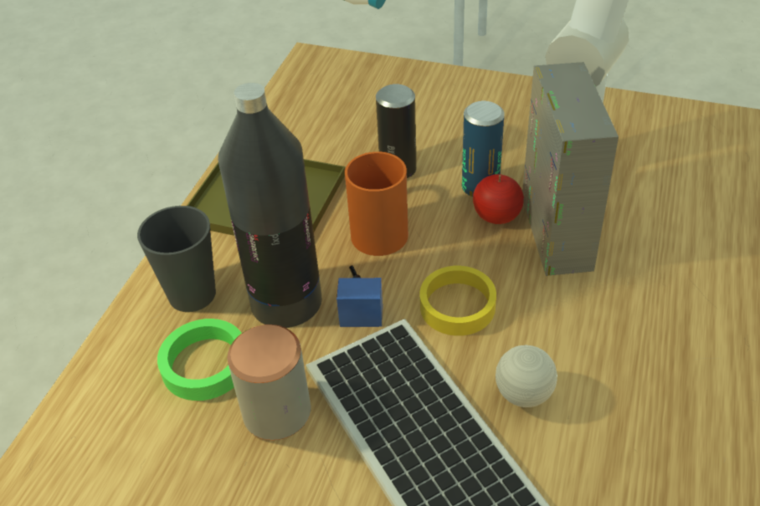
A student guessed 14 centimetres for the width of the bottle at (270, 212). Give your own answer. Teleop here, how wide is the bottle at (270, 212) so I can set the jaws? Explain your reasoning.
Depth ≈ 93.1 cm
Edge pixels: (230, 213), (308, 196)
Span in pixels = √((308 - 230)² + (213 - 196)²) = 80 px
Focal length ≈ 870 px
True span = depth × span in pixels / focal length = 93.1 × 80 / 870 = 8.6 cm
